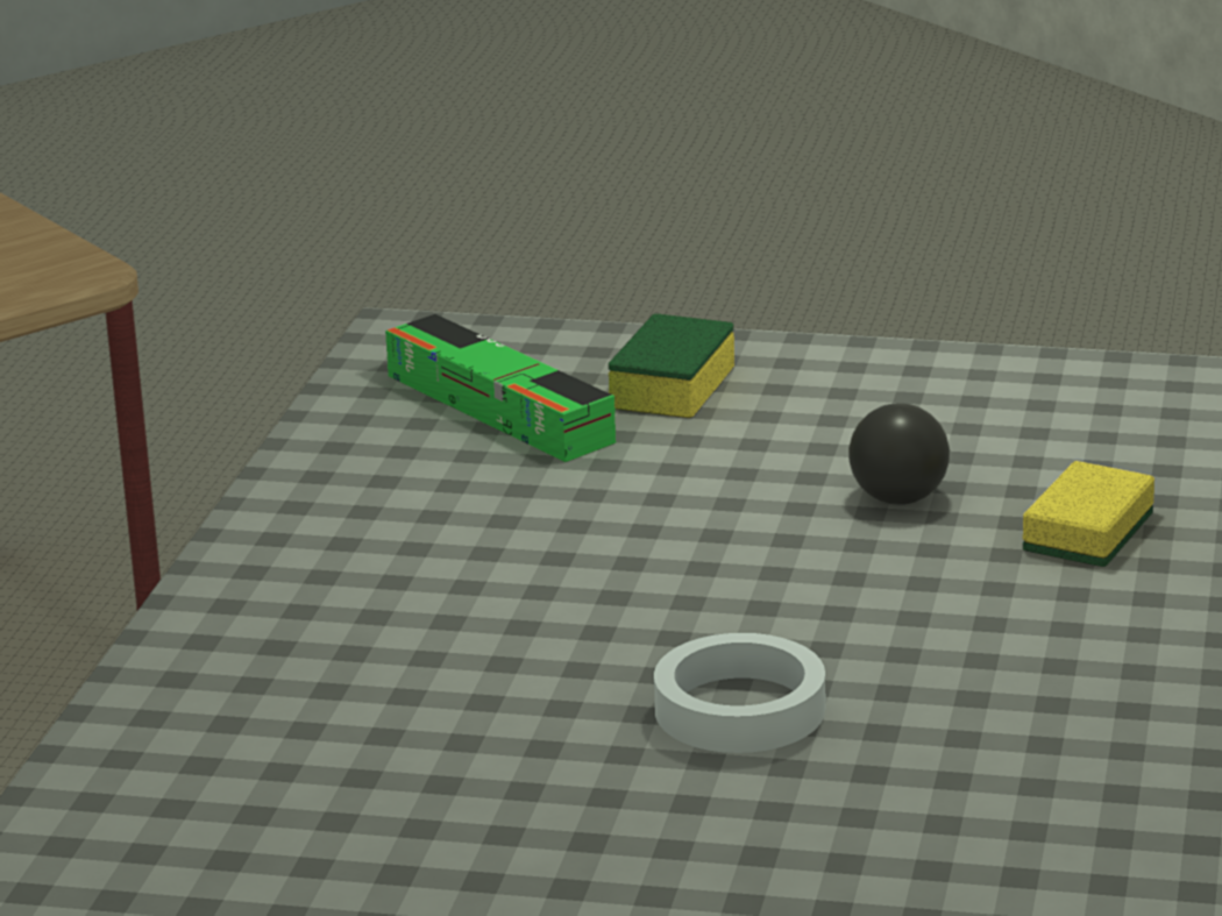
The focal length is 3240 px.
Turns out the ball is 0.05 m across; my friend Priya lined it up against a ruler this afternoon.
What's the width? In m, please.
0.05 m.
